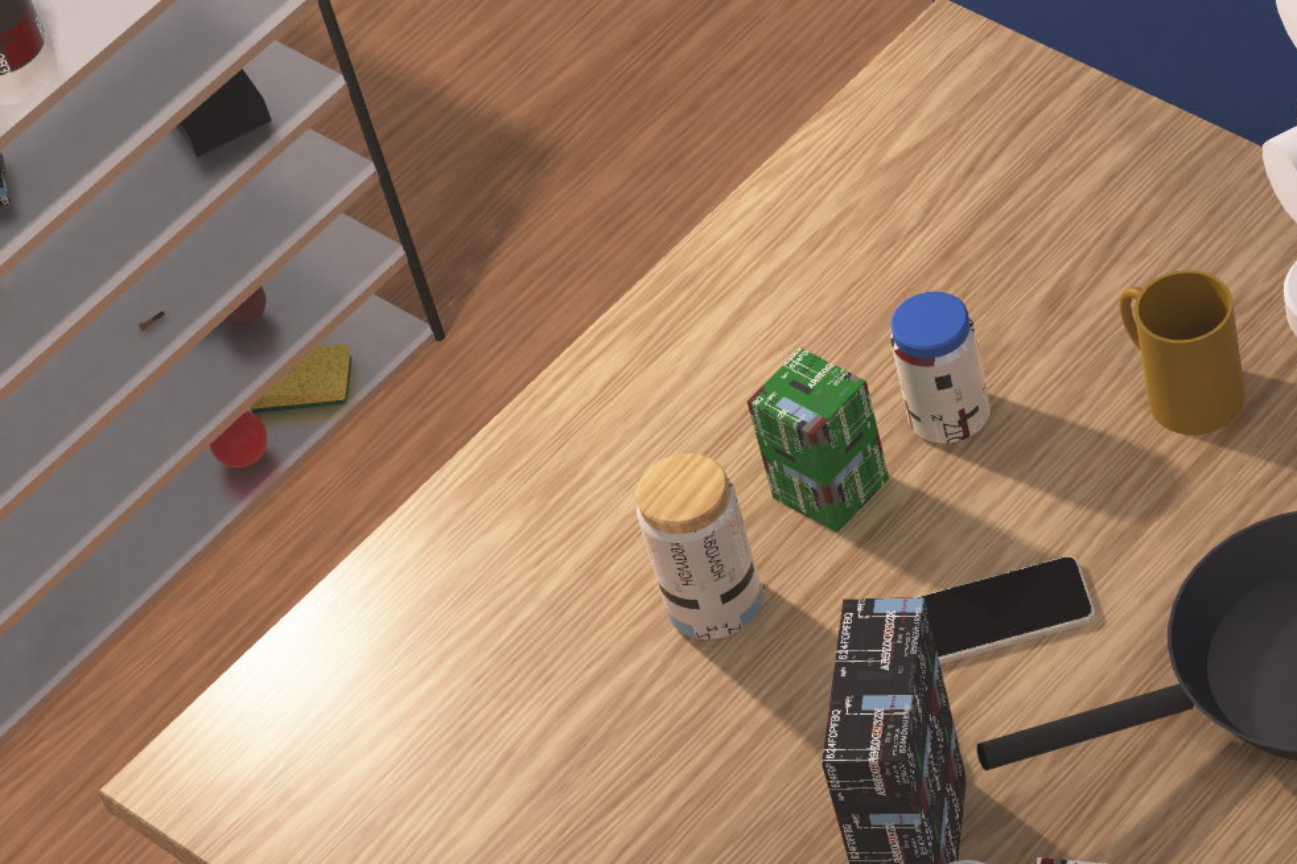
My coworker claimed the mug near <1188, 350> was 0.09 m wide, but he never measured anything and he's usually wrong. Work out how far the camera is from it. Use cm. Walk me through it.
True size ≈ 7.9 cm
Opposite edges: (1144, 367), (1237, 337)
Apparent size = √((1237 - 1144)² + (367 - 337)²) = 98 px
Focal length ≈ 4260 px
Depth = focal length × true size / apparent size = 4260 × 7.9 / 98 = 343.4 cm
